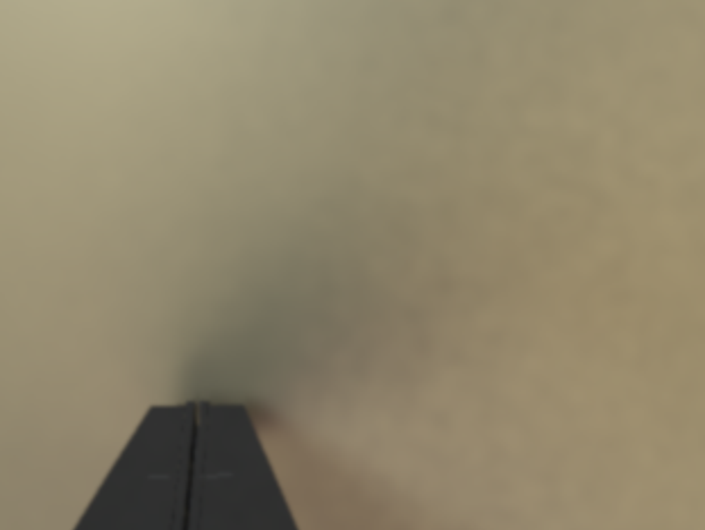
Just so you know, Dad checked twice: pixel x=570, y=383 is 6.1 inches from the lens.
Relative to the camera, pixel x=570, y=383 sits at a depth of 6.1 inches.
